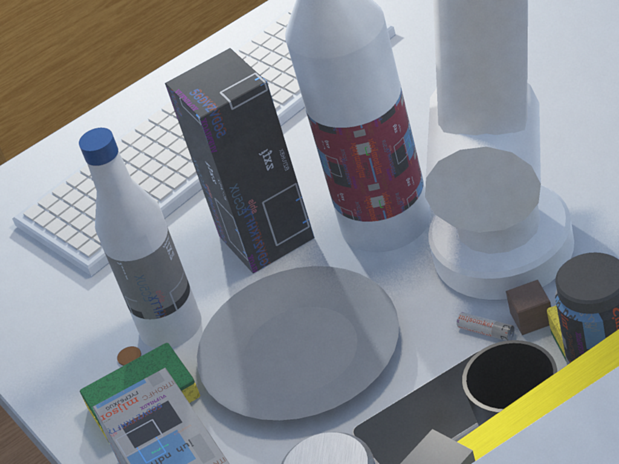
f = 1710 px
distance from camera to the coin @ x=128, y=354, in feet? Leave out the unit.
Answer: 5
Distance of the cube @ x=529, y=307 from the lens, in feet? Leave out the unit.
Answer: 5
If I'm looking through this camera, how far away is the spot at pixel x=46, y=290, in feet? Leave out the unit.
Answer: 5
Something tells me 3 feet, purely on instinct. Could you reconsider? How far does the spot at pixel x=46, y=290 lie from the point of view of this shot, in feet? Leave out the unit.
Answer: 5
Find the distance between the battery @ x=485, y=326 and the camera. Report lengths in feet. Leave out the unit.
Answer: 5
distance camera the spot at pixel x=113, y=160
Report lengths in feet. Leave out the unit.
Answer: 5
